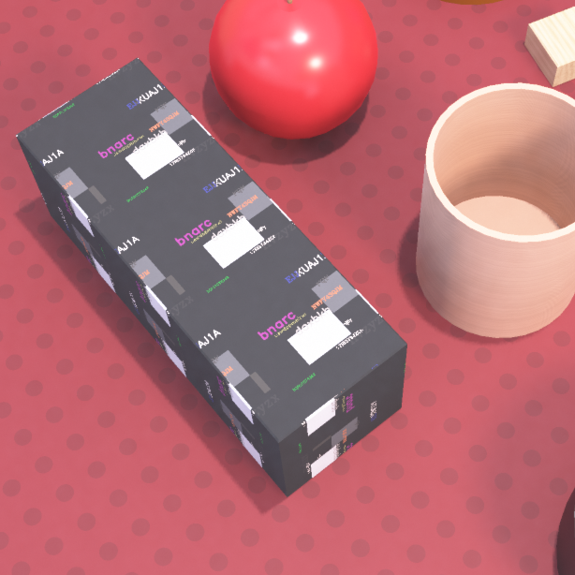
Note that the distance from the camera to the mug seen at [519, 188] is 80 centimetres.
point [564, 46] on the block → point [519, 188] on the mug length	11.8 centimetres
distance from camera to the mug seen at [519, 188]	80 centimetres
